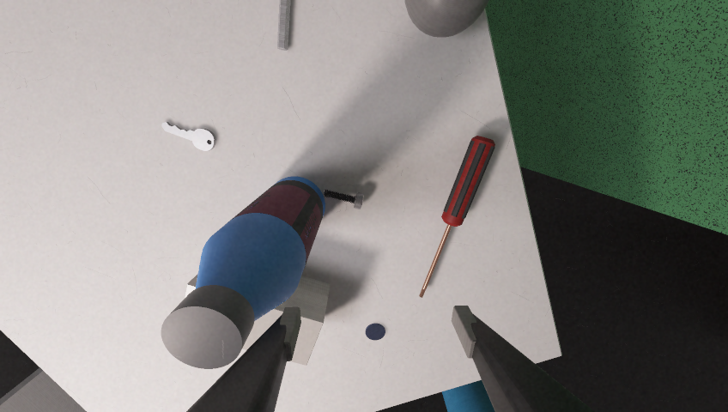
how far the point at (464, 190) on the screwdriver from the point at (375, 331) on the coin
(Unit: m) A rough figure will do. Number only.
0.18
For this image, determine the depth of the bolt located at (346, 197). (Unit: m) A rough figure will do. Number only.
0.24
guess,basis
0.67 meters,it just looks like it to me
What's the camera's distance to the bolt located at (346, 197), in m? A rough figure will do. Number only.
0.24
